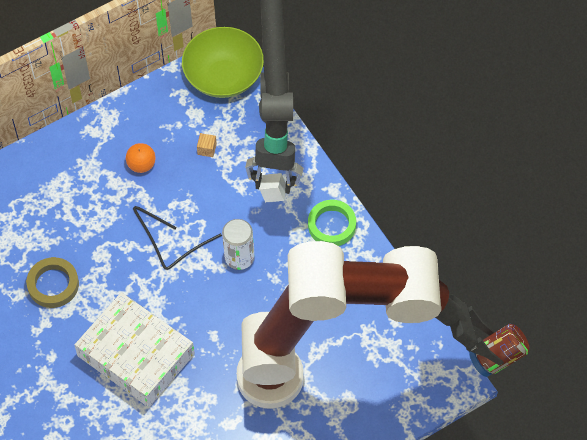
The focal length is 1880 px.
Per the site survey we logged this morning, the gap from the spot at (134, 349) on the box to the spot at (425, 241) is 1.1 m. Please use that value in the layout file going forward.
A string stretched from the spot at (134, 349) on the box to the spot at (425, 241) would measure 1.1 m.
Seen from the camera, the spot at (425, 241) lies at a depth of 4.19 m.
